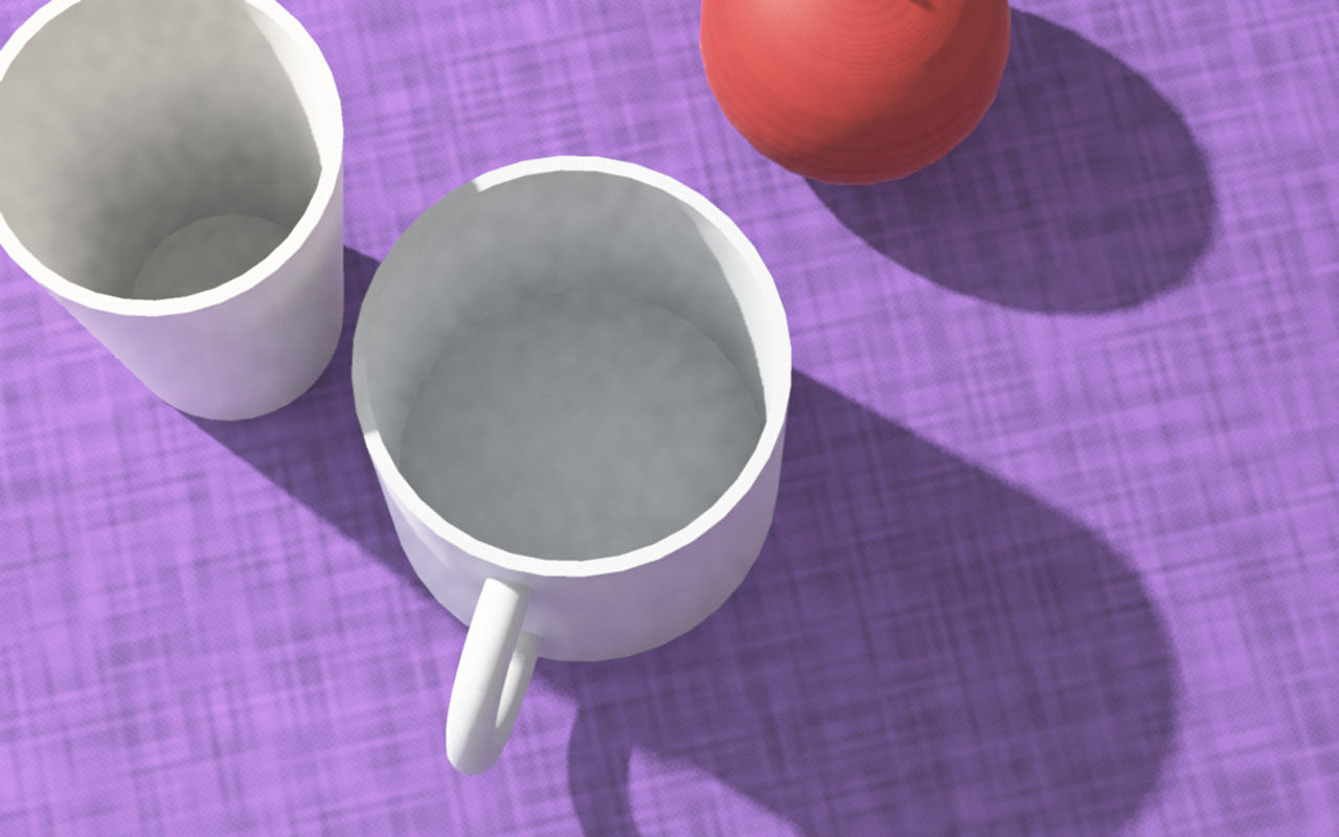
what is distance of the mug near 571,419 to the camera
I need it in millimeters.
~740 mm.
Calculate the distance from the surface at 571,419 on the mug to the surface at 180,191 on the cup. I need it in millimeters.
~104 mm.
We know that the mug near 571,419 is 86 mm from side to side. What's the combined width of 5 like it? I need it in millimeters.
430 mm.
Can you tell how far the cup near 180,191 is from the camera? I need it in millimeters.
~740 mm.
